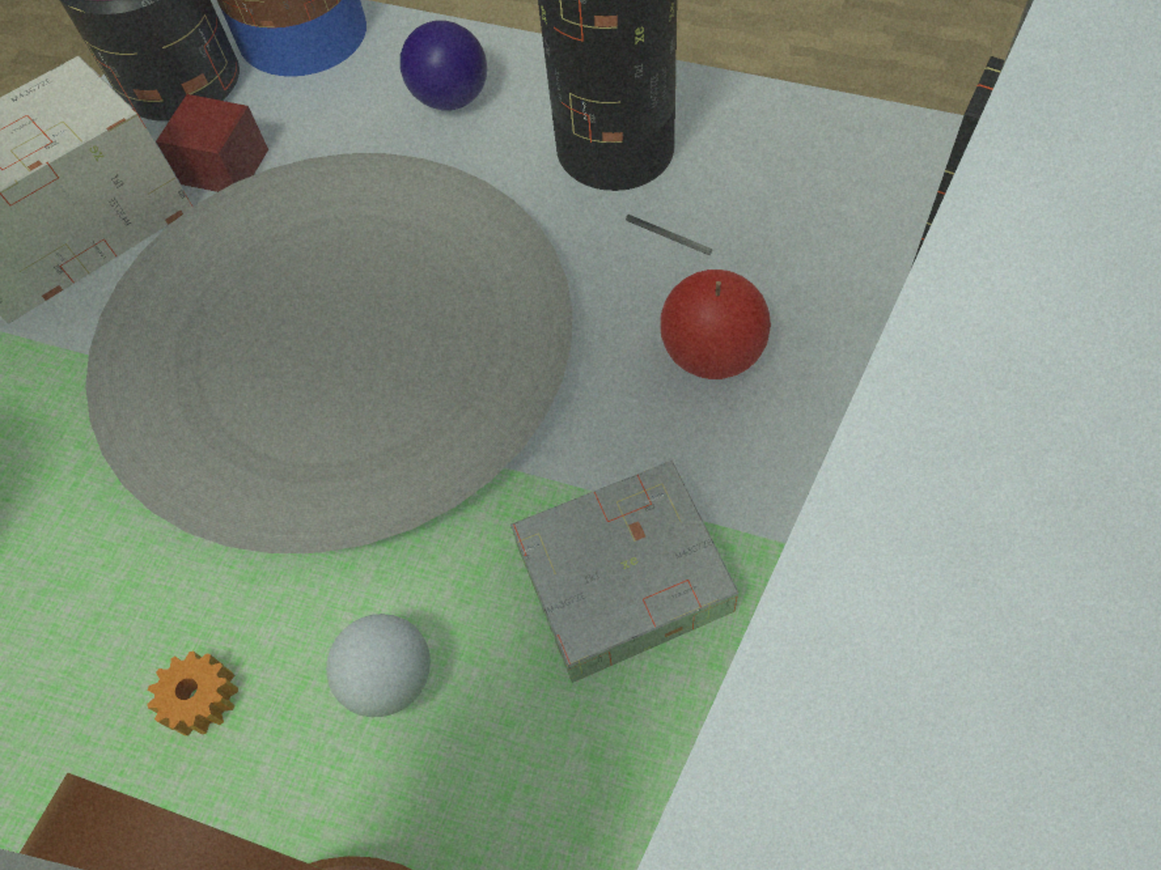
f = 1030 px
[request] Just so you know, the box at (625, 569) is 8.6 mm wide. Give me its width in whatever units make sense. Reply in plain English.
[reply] About 8.6 cm, going by the photo. Is 8.6 mm a typo?
